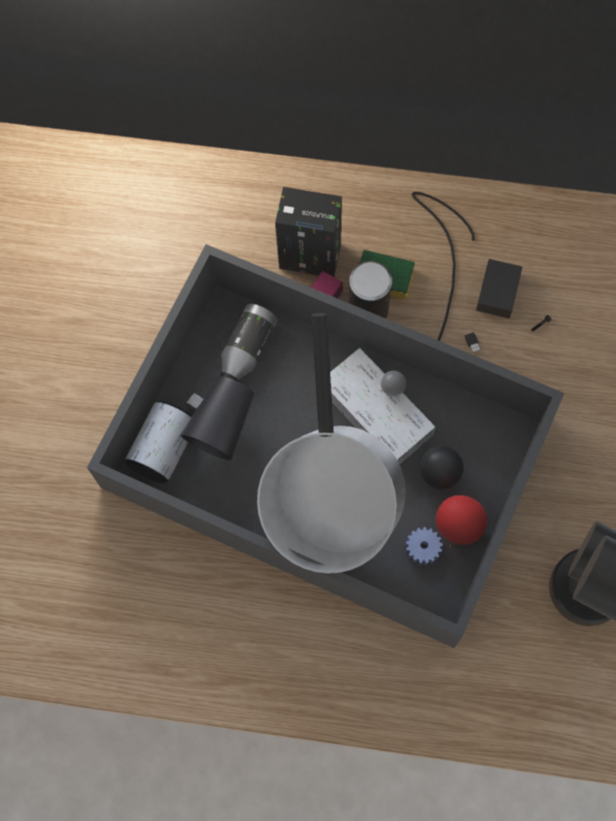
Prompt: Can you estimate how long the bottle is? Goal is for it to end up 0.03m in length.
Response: It comes to about 0.13m.

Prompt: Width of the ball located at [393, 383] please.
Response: Something like 0.04m.

